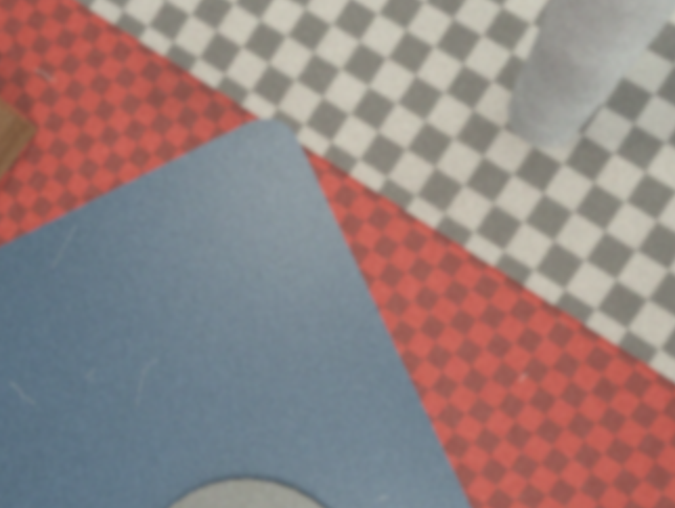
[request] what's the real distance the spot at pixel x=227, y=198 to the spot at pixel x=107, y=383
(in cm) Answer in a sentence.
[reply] It's about 9.5 centimeters.
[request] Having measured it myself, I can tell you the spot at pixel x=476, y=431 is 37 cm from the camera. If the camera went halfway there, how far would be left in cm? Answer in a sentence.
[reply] That comes to 18.5 centimeters.
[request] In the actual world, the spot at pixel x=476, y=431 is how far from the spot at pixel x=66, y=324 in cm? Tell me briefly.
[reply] 18.1 centimeters
